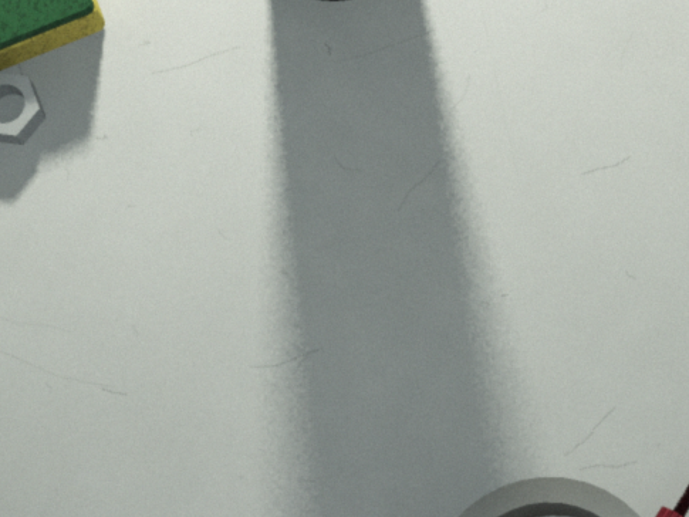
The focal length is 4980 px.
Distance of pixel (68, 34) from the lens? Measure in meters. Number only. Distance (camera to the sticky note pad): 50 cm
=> 2.05
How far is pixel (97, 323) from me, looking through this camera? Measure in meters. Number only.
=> 2.03
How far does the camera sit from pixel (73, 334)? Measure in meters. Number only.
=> 2.03
